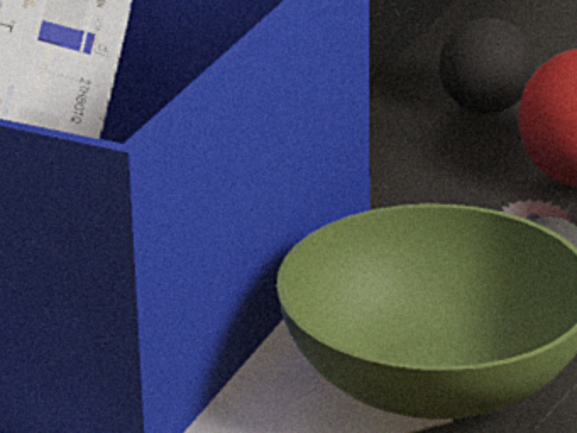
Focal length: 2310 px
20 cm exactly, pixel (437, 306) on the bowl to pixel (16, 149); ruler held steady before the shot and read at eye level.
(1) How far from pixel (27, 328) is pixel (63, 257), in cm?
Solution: roughly 3.7cm
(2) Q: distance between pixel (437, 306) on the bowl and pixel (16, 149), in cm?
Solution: 20cm
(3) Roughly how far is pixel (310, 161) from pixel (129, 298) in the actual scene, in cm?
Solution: roughly 14cm
